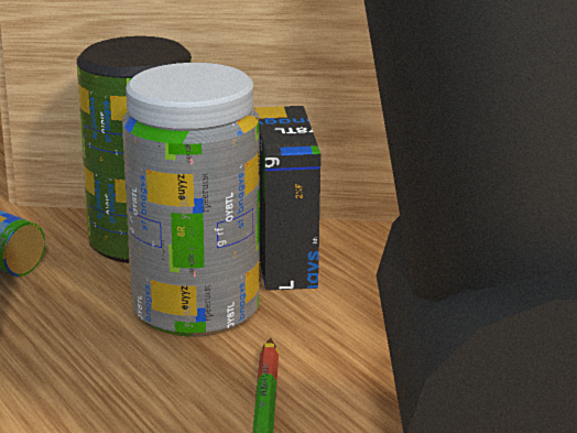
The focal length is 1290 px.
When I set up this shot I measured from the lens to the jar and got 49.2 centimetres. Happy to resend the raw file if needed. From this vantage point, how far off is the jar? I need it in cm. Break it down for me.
Distance from the camera = 49.2 cm (your figure)
There's nothing to calculate: the depth is 49.2 cm.
